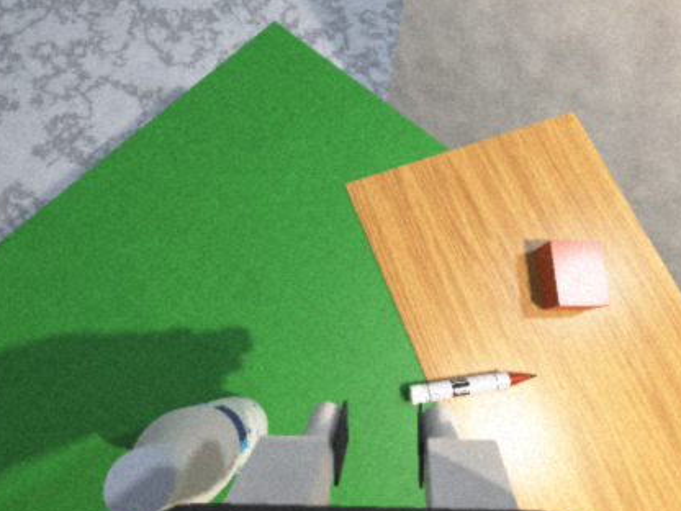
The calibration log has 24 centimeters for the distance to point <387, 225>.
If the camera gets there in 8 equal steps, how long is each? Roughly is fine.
3 centimeters
